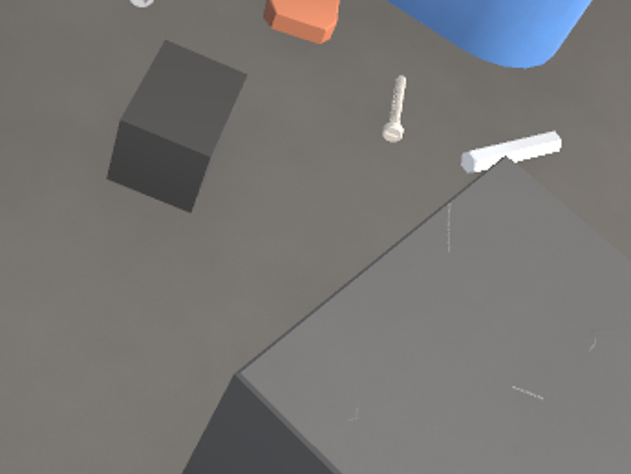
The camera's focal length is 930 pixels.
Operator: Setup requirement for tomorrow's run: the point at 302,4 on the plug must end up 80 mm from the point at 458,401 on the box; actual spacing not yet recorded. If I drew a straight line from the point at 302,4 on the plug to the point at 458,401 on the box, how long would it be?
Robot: About 214 mm apart.
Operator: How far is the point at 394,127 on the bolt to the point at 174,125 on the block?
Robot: About 96 mm apart.
